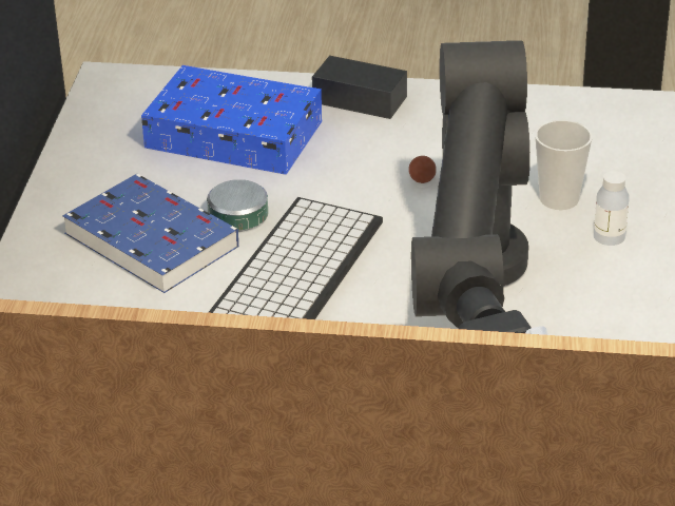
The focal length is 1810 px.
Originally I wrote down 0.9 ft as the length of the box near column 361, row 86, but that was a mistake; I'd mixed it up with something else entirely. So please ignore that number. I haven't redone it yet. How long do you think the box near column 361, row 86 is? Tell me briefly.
Around 0.5 ft long.

